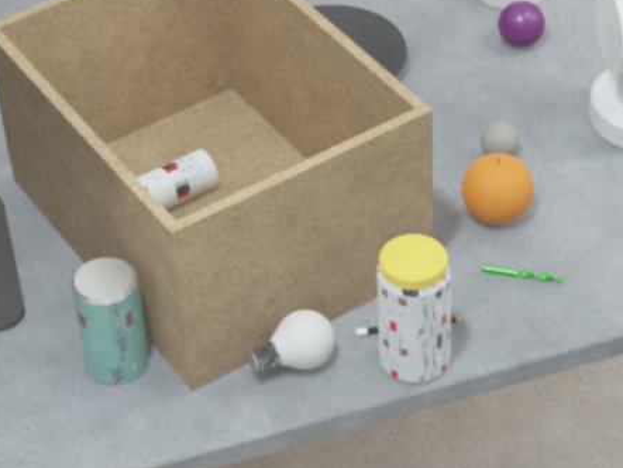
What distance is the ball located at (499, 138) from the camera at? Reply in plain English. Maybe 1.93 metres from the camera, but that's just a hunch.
Maybe 2.12 metres.
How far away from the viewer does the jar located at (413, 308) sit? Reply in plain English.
Around 1.83 metres.
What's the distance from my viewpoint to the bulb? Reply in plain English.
The camera is 1.9 metres from the bulb.
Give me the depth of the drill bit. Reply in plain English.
The camera is 2 metres from the drill bit.
